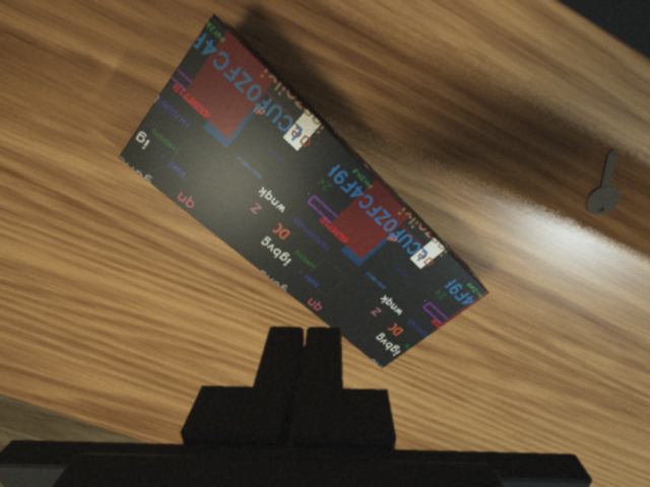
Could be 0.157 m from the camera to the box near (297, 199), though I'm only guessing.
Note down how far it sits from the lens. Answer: 0.205 m
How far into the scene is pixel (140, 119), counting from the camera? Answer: 0.229 m
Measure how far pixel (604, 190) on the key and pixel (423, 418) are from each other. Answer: 0.266 m
